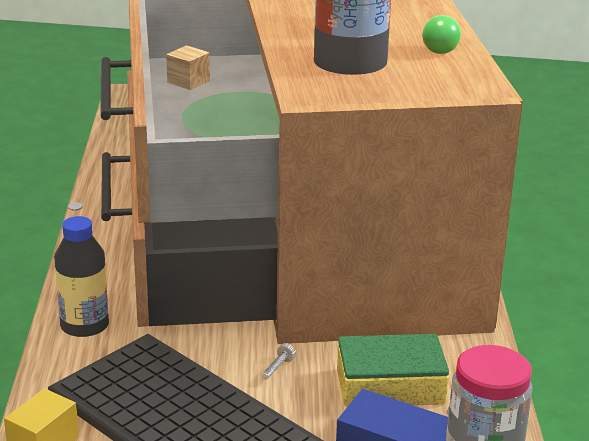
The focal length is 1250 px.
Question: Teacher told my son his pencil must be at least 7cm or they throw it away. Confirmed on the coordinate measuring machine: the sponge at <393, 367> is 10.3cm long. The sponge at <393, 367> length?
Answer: 10.3cm

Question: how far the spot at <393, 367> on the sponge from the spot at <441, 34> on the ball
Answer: 33.5cm

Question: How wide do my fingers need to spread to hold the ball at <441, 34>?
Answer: 3.8cm

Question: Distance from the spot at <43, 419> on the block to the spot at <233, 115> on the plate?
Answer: 46.1cm

